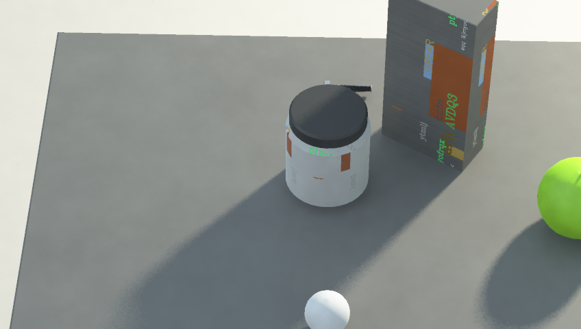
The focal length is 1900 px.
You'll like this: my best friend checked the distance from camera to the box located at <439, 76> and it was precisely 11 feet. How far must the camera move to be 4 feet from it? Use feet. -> 7 feet
